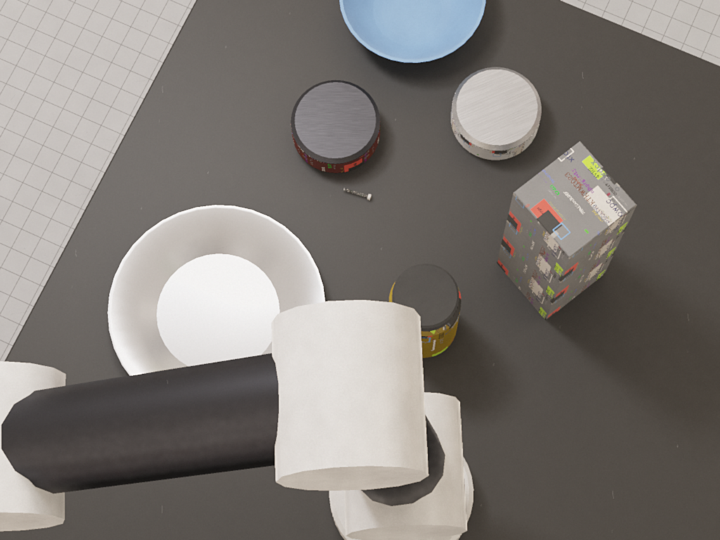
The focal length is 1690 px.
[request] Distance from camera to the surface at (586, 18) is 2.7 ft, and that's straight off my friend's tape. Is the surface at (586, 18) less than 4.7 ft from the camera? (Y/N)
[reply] Y.
